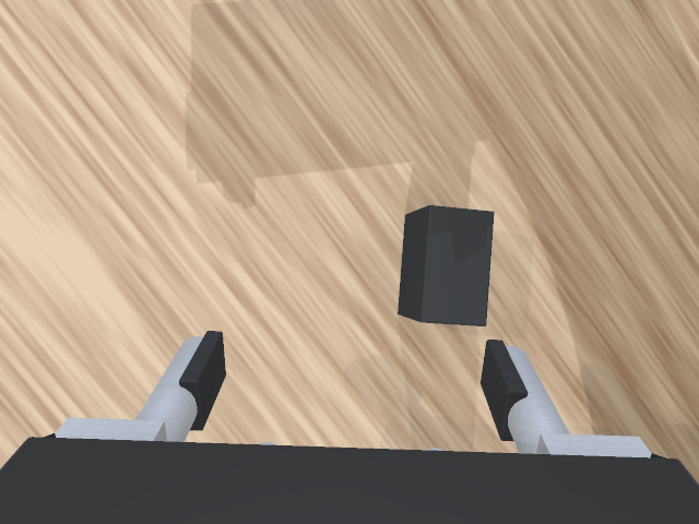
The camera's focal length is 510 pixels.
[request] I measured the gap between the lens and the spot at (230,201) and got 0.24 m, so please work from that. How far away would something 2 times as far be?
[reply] It works out to 0.48 m.
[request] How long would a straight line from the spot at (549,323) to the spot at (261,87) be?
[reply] 0.186 m
